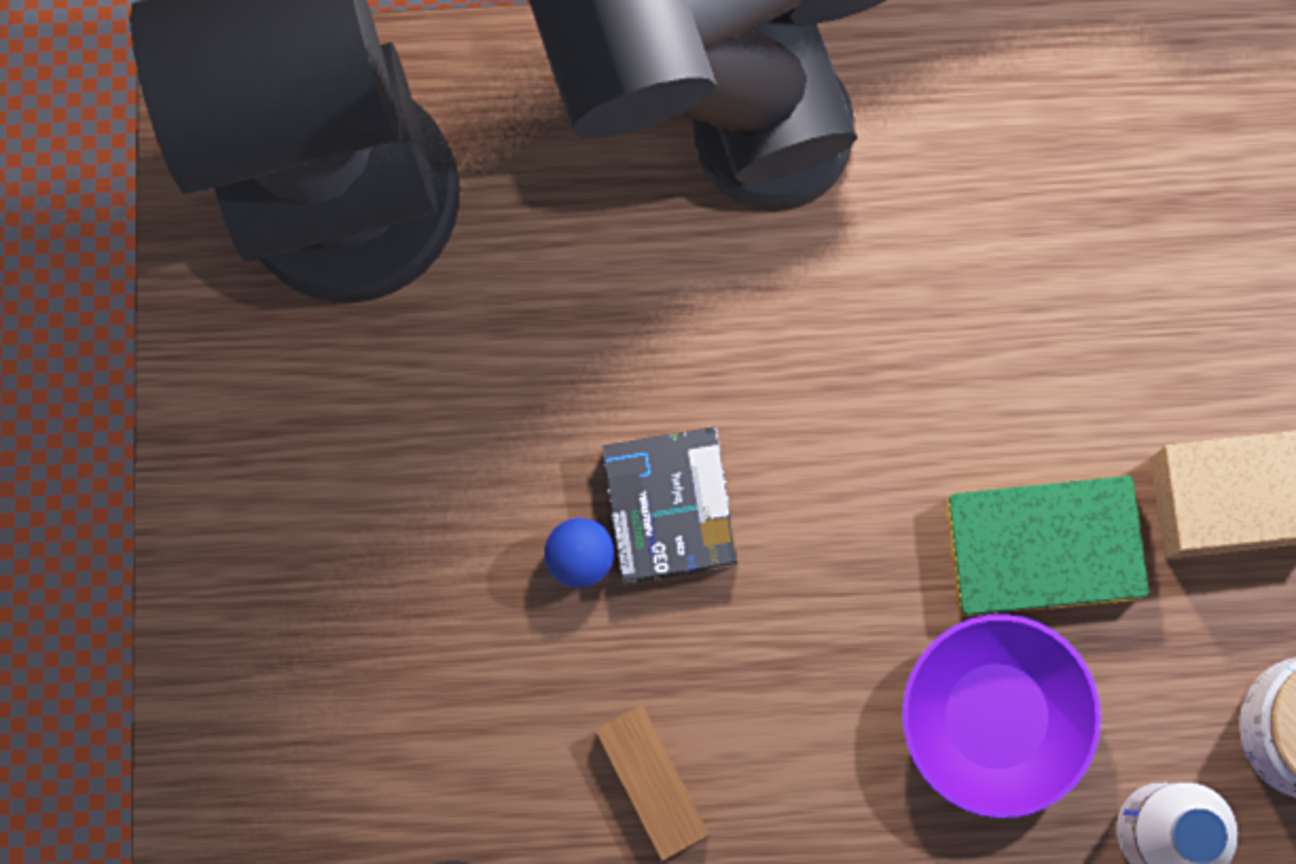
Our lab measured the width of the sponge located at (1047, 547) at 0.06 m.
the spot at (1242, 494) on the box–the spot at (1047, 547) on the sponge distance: 0.1 m
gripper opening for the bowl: 0.1 m
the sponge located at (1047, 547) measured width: 0.06 m
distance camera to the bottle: 1.14 m
